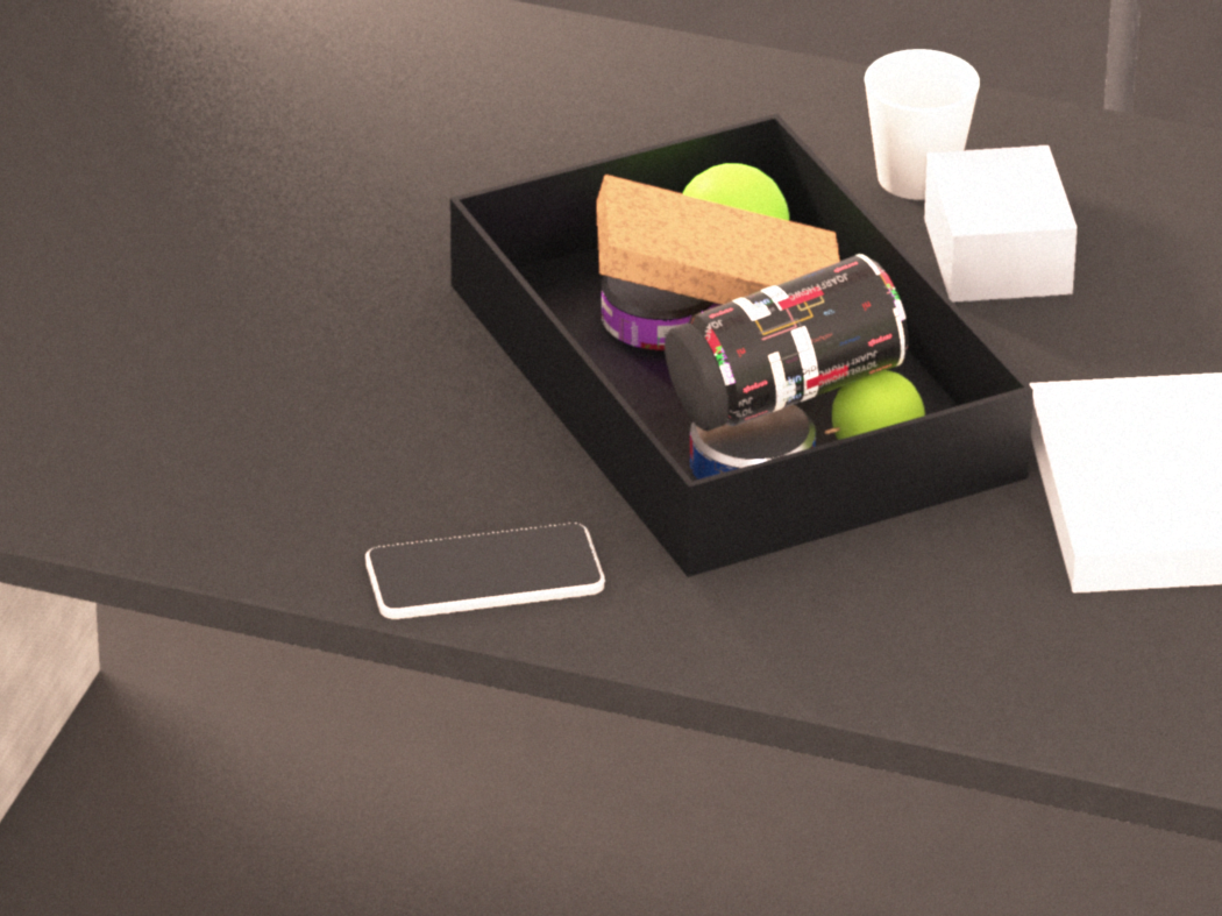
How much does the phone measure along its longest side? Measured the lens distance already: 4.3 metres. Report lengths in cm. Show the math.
Depth ≈ 430.0 cm, as given
Opposite edges: (373, 584), (596, 556)
Apparent span = √((596 − 373)² + (584 − 556)²) = 225 px
Focal length ≈ 5770 px
True span = depth × apparent span ÷ focal length = 430.0 × 225 ÷ 5770 = 16.8 cm
